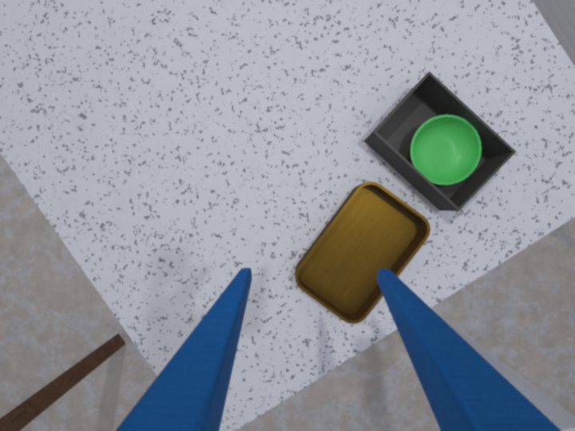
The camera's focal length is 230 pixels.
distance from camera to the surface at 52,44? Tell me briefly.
That's 33 cm.
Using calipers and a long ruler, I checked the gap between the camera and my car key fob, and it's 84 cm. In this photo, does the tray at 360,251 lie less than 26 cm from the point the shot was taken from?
Nope
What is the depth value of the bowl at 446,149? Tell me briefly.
31 cm from the camera.
